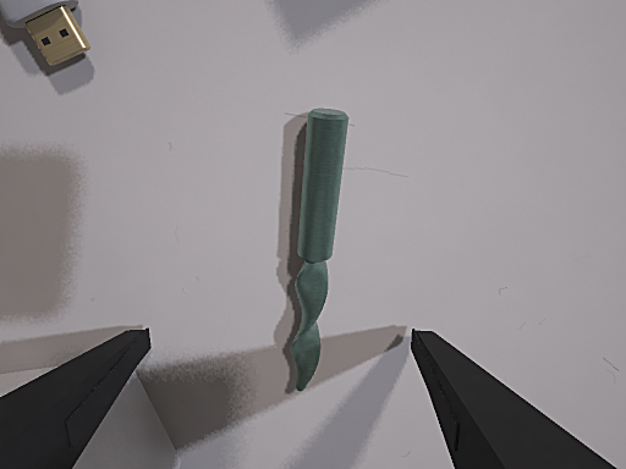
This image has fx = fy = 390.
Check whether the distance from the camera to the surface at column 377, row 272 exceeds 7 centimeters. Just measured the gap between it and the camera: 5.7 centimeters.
Nope.
